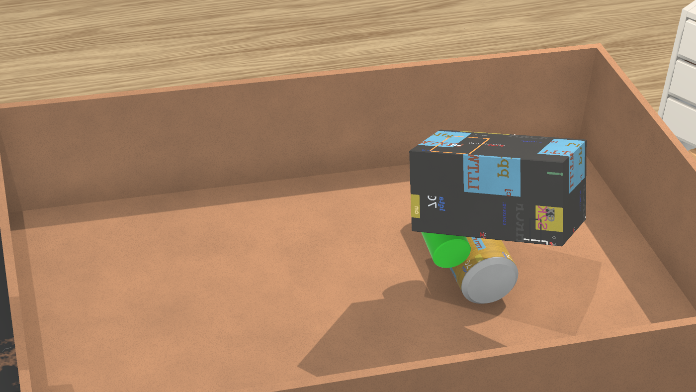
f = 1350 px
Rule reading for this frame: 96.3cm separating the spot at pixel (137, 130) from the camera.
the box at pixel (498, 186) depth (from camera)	83.5cm.
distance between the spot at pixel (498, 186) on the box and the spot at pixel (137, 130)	27.7cm.
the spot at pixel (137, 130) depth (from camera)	96.3cm.
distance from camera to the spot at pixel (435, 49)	249.2cm.
